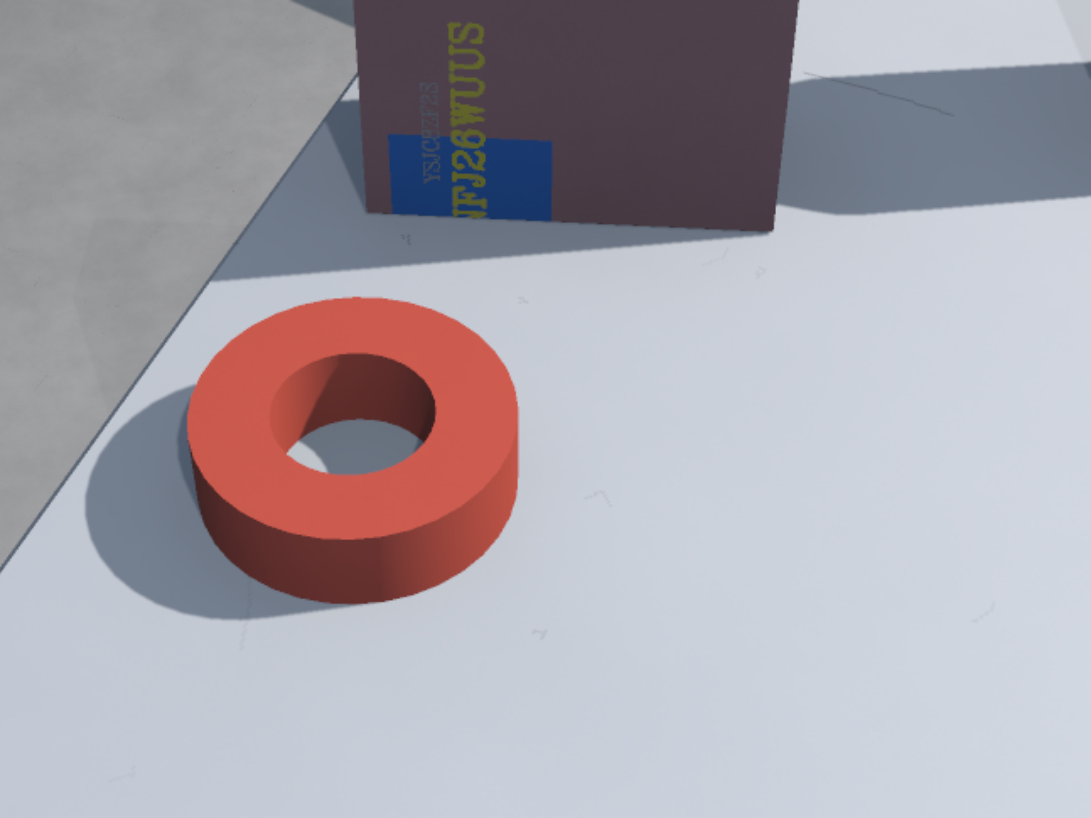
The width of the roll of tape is 62 millimetres.
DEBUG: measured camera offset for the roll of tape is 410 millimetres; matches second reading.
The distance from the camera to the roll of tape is 410 millimetres.
